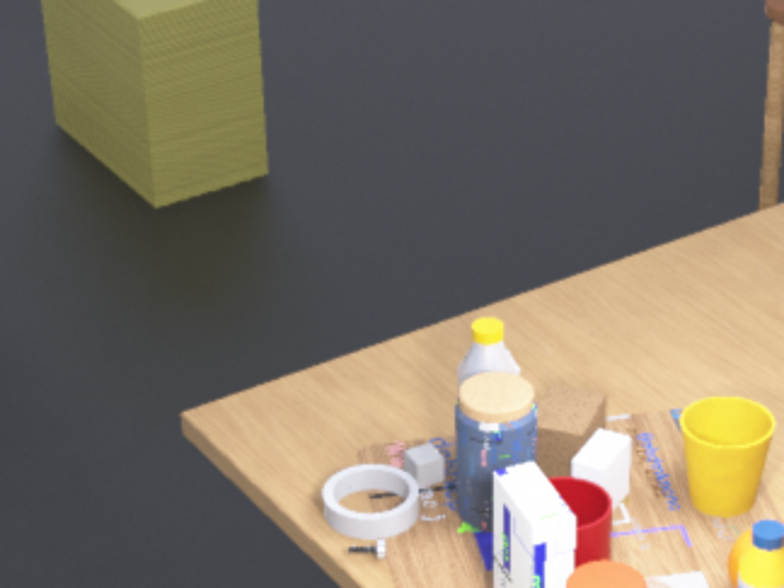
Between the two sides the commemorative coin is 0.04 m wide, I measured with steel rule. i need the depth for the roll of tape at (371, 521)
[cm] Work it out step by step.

Physical size ≈ 8.9 cm
Edge pixels: (325, 502), (417, 502)
Apparent size = 417 - 325 = 92 px
Focal length ≈ 2500 px
Depth = focal length * physical size / apparent size = 2500 * 8.9 / 92 = 241.8 cm
